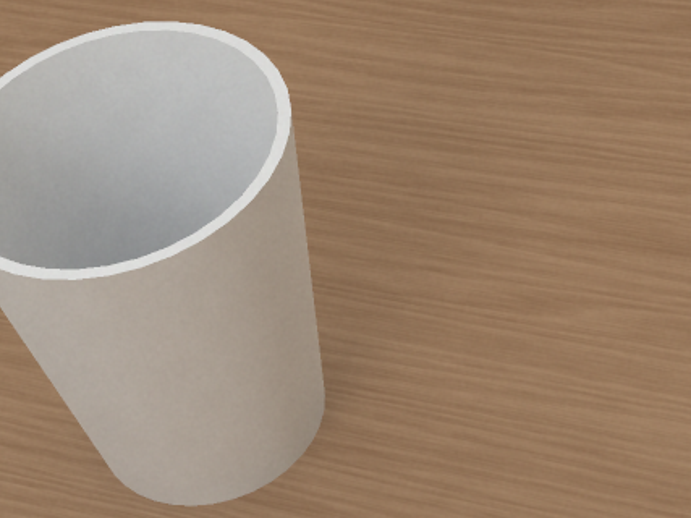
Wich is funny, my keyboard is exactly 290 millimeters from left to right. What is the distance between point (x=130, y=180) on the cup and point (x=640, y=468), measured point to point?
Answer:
140 millimeters
